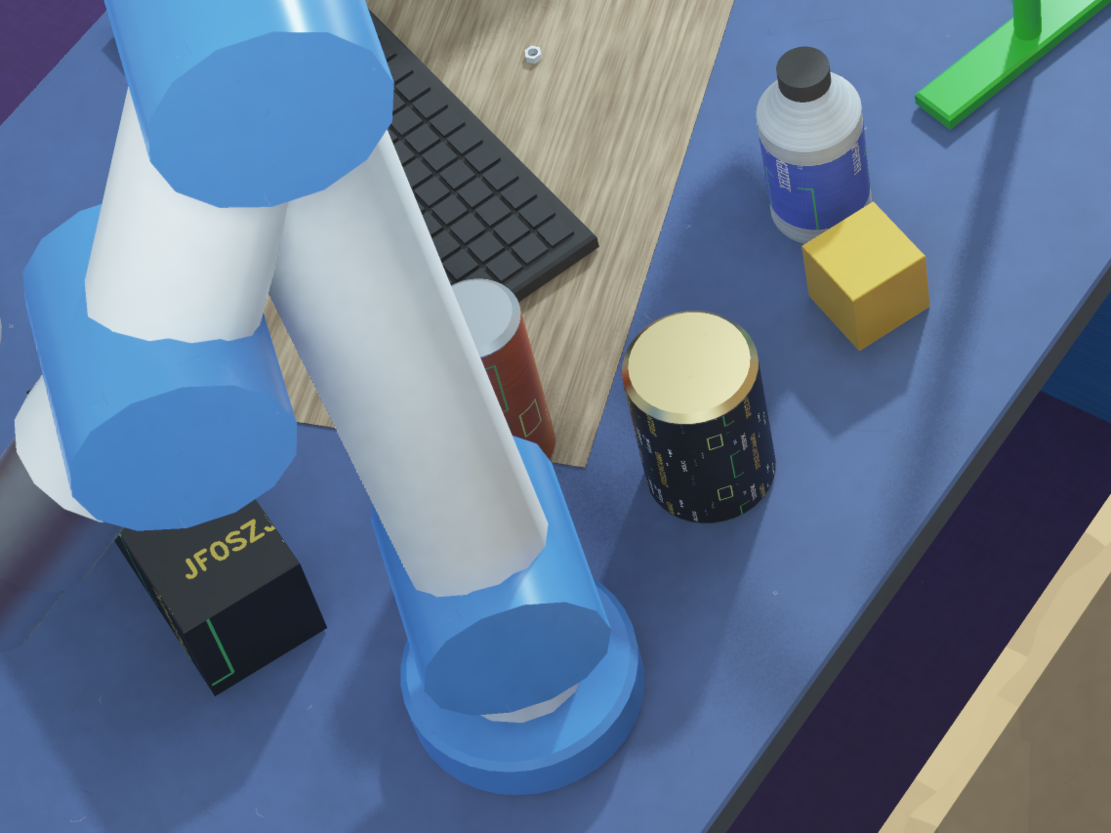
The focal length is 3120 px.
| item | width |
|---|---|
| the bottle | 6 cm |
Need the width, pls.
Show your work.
Actual size ≈ 6.0 cm (from the question)
There's nothing to calculate: the width is 6.0 cm.
